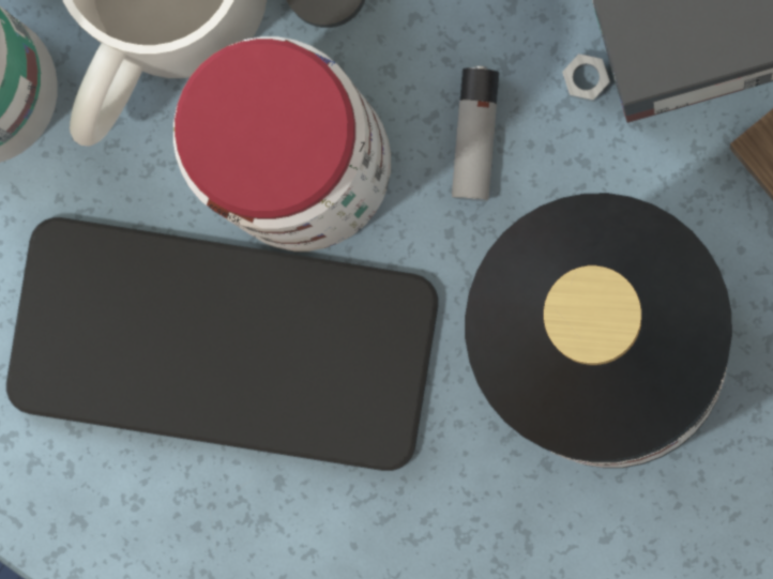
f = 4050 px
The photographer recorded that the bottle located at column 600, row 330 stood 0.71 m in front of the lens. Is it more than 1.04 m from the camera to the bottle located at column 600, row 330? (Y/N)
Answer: N.
